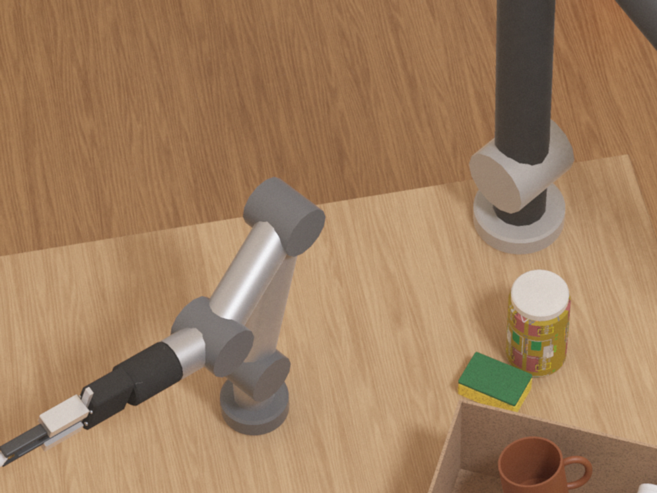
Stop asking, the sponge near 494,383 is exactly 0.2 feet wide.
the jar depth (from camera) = 11.2 feet
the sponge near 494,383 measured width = 0.2 feet
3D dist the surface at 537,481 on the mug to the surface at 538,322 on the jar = 0.7 feet
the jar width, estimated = 0.3 feet
